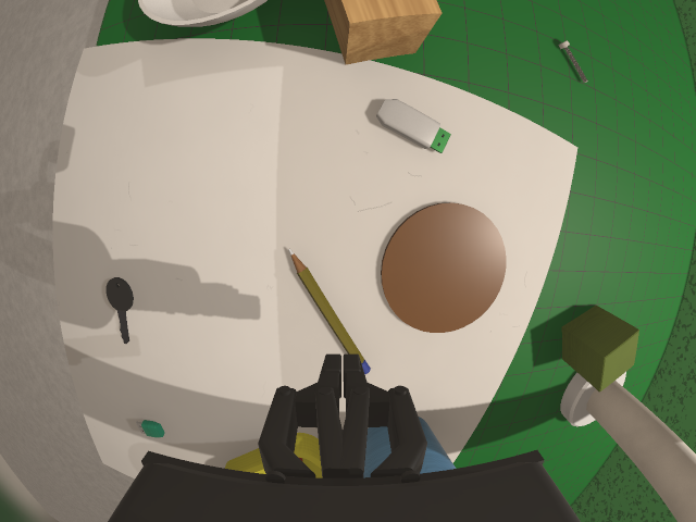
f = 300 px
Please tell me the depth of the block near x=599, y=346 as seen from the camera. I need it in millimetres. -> 170
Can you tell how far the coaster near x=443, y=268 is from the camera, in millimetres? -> 191
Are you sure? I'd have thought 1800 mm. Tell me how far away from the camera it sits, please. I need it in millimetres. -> 191
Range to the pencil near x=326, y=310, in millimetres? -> 190
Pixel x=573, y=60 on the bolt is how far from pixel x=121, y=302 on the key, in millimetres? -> 404
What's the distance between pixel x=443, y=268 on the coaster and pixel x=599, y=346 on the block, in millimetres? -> 148
